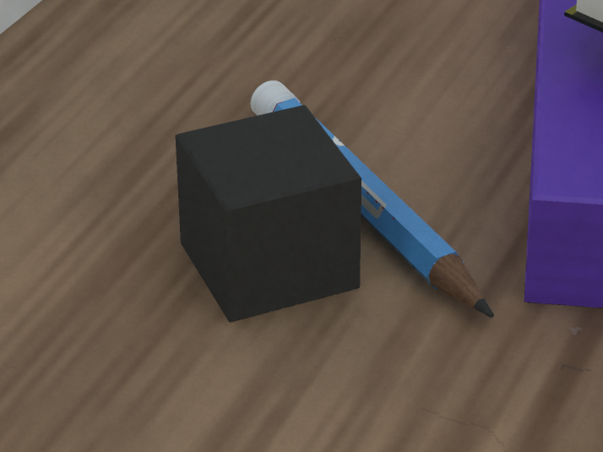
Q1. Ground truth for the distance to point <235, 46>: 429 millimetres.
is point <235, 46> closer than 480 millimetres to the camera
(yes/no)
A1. yes

